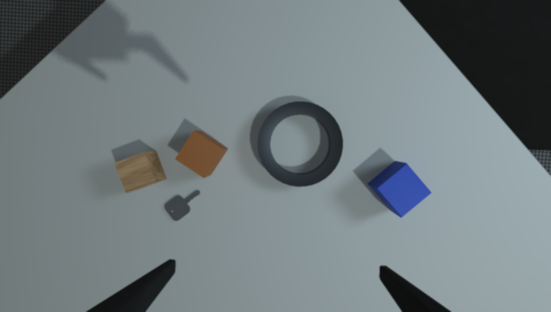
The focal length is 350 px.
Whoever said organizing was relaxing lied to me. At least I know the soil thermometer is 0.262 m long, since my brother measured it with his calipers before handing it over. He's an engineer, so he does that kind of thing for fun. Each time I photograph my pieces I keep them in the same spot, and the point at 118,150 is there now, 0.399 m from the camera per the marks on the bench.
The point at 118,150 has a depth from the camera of 0.399 m.
